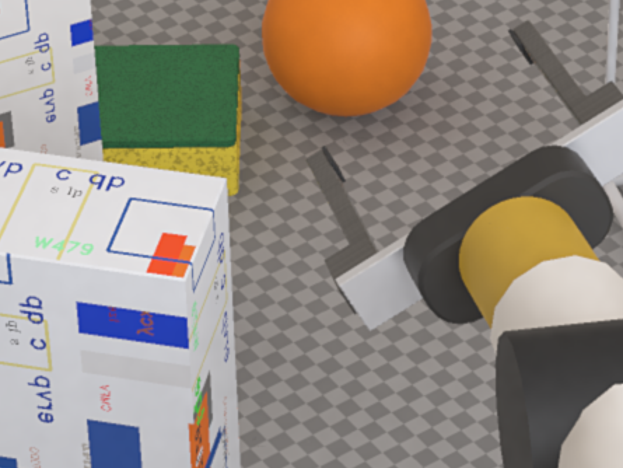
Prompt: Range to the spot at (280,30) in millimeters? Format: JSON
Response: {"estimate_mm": 1452}

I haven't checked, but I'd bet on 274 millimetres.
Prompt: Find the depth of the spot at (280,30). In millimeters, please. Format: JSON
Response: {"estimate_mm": 1452}

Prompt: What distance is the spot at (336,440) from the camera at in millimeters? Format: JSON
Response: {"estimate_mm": 1318}

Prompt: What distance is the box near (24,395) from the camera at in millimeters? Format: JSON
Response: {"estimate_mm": 1134}

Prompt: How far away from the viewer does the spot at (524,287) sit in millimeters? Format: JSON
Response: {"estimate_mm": 1023}

